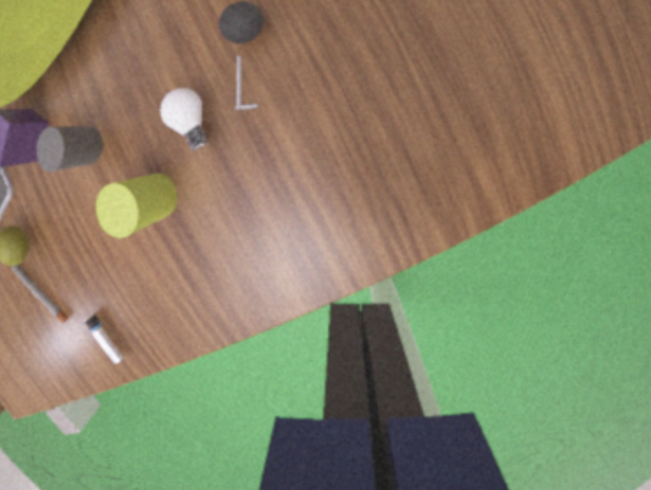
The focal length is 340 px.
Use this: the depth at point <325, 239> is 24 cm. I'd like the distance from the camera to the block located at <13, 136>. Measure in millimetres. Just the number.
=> 181
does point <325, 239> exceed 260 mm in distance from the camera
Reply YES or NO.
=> NO
